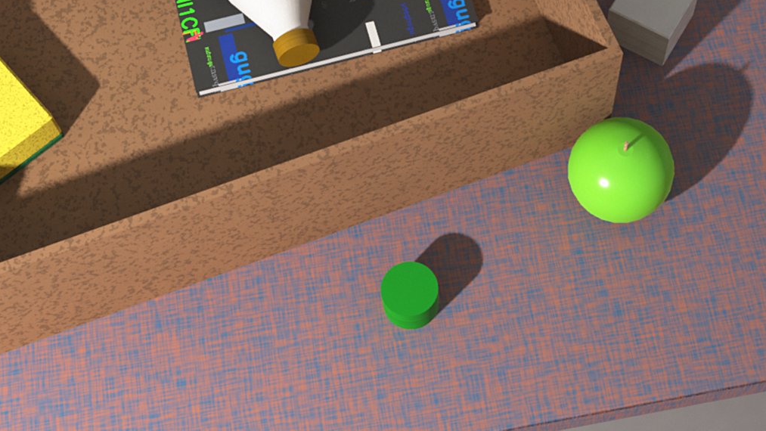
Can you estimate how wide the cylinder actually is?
~4 centimetres
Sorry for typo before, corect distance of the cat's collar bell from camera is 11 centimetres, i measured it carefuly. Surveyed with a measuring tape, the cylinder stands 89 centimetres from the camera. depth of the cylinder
89 centimetres
